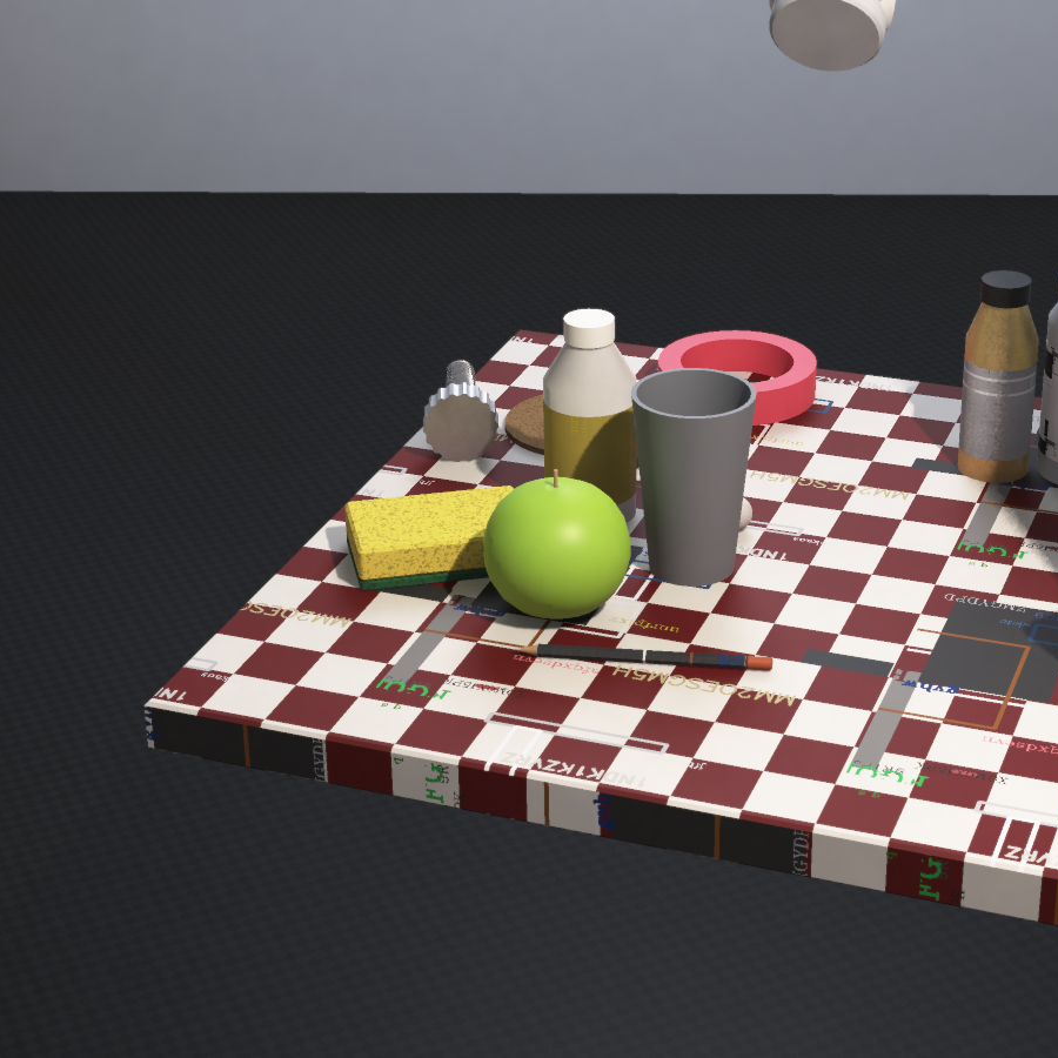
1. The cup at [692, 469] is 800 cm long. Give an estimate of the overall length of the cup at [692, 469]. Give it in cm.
I think there's been a mix-up: it looks like 13 cm, not 800 cm.
